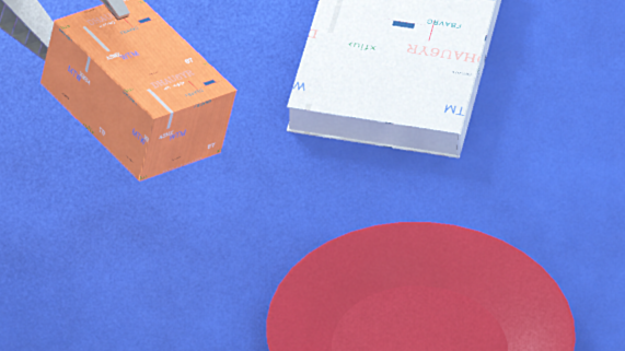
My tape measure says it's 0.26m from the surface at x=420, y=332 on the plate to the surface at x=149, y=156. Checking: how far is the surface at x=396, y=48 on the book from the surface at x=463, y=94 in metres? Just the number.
0.07
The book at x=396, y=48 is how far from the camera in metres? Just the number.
4.15
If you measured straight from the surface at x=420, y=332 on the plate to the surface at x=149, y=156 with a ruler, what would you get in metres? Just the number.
0.26
